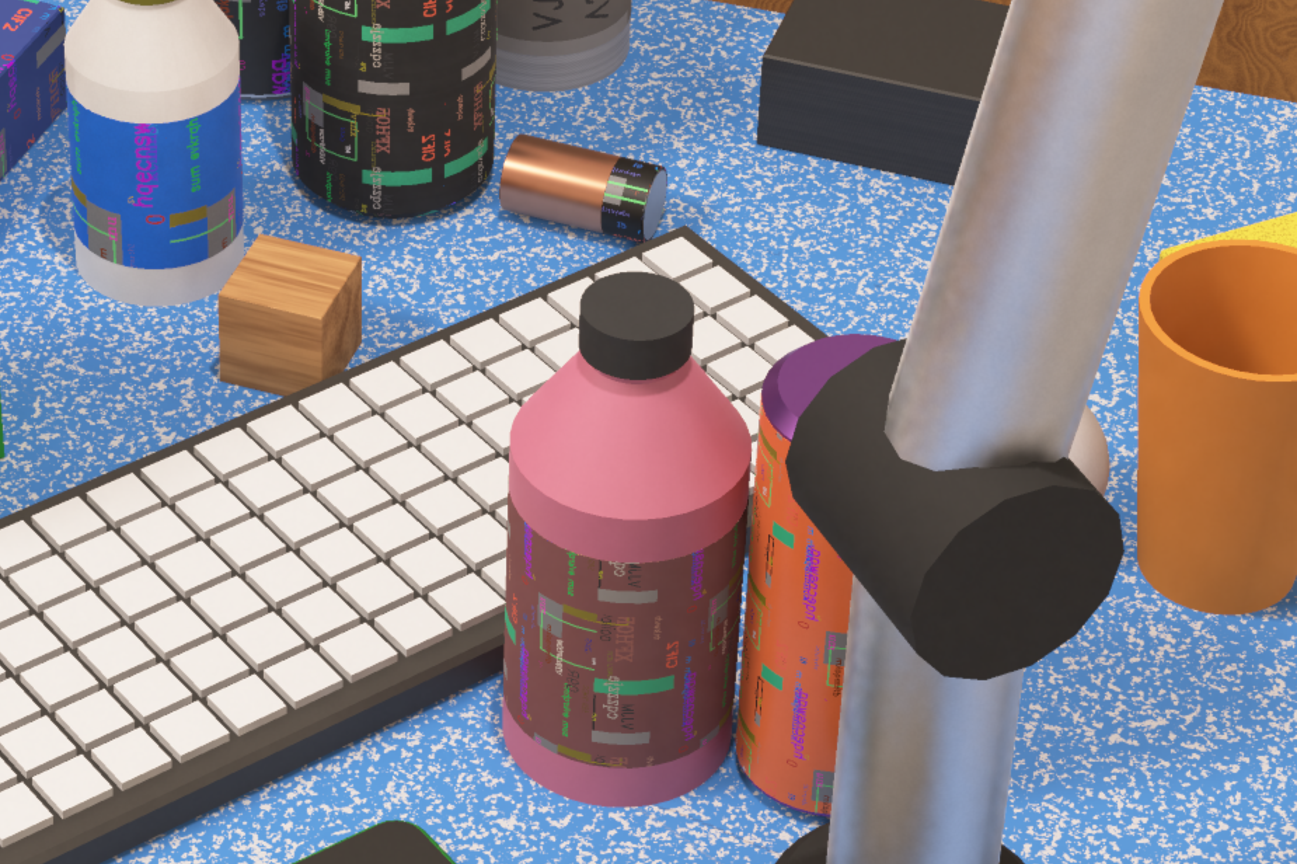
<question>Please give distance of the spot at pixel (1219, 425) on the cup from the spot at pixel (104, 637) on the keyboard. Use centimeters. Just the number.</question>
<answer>32</answer>
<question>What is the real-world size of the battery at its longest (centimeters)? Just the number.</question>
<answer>5</answer>
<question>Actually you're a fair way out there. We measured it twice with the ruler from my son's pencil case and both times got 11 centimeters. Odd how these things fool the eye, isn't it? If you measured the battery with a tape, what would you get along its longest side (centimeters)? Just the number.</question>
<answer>11</answer>
